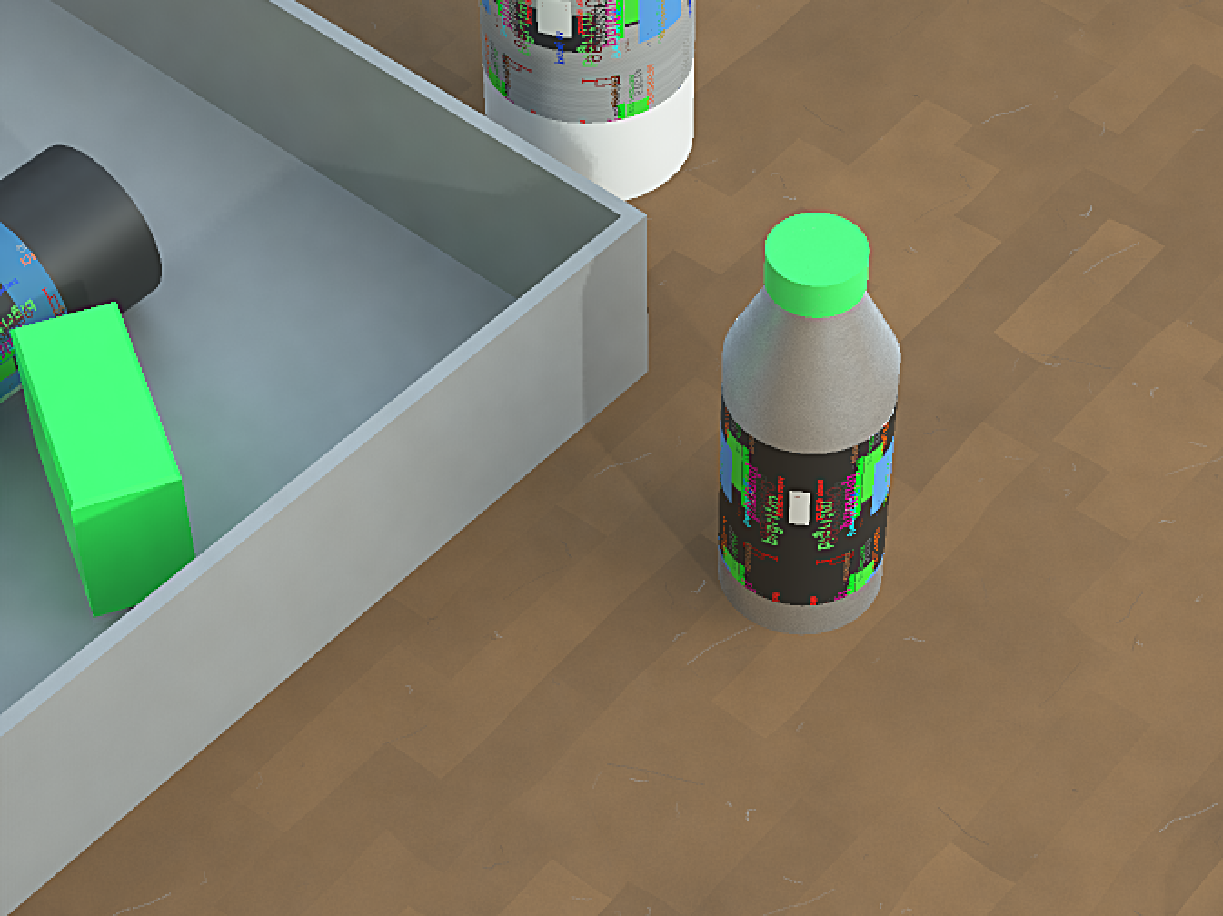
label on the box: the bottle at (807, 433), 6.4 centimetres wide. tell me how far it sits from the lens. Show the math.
Real span ≈ 6.4 cm (your figure)
Edge pixels: (721, 416), (892, 430)
Apparent span = √((892 - 721)² + (430 - 416)²) = 172 px
Focal length ≈ 3050 px
Distance = focal length · real span / apparent span = 3050 · 6.4 / 172 = 113.5 cm
